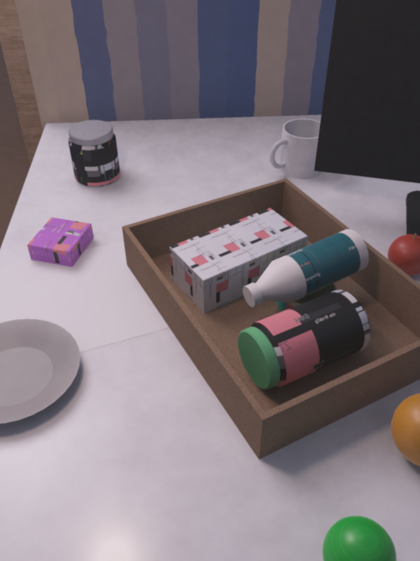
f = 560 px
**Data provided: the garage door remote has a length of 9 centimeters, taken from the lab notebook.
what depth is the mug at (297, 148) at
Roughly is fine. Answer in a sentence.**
Seen from the camera, the mug at (297, 148) lies at a depth of 106 centimeters.

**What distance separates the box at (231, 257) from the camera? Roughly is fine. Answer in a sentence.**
The distance between the lens and the box at (231, 257) is 80 centimeters.

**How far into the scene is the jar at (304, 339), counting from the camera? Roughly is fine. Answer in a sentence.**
The jar at (304, 339) has a depth from the camera of 66 centimeters.

